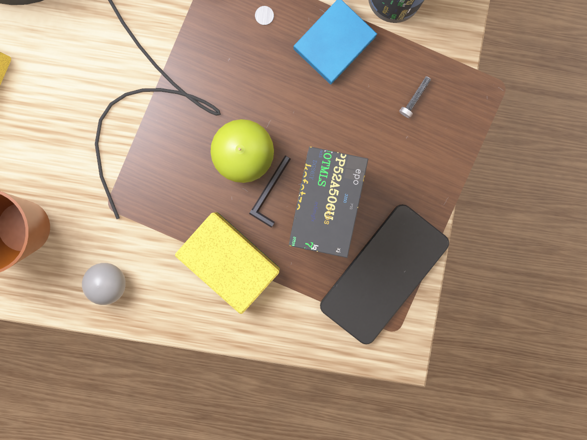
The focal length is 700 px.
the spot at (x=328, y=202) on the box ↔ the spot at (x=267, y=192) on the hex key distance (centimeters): 14.9
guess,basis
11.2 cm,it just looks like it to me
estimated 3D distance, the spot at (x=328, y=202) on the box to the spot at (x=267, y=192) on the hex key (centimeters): 14.9
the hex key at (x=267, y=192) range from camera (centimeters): 81.4
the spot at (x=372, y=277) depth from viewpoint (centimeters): 81.6
